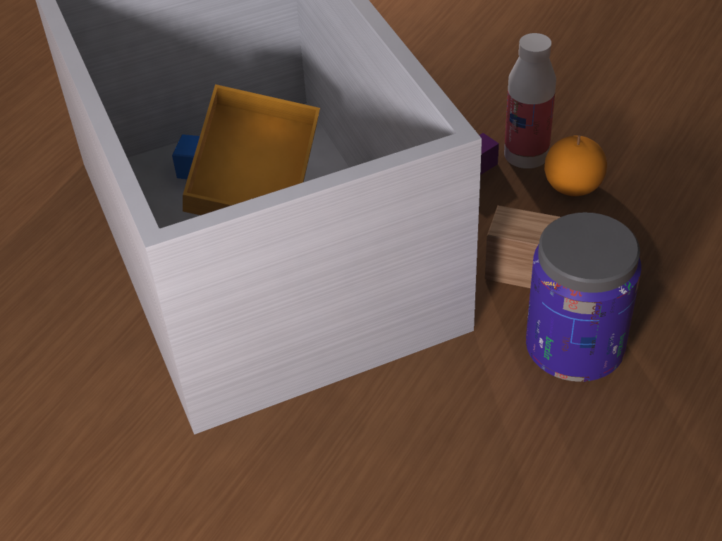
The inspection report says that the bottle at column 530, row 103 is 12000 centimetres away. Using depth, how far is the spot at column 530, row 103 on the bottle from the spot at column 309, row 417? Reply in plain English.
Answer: Around 37.9 centimetres, point to point.
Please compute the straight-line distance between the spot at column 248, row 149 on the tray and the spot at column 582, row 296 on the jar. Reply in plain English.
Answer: About 33.9 centimetres apart.
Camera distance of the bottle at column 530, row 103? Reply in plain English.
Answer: 12000 centimetres can't be right. It looks like about 108.5 centimetres.
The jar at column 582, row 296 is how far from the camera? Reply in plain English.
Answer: That's 87.6 centimetres.
